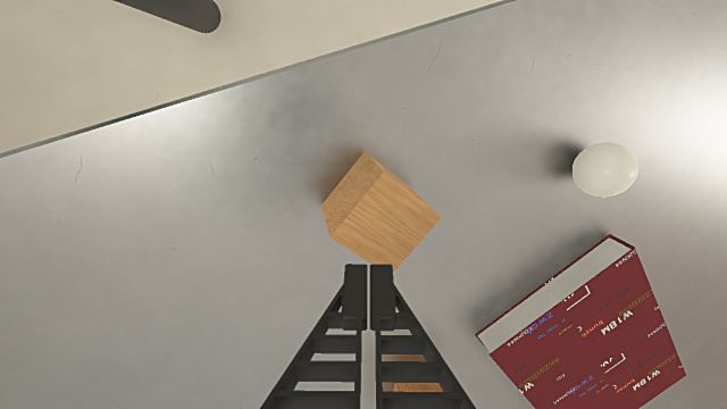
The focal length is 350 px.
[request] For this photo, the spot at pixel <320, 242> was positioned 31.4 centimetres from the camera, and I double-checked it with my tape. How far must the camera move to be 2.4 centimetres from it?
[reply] 29 centimetres
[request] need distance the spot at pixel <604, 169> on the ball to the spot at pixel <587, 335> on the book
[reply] 21.1 centimetres
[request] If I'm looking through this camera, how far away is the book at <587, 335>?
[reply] 39.8 centimetres
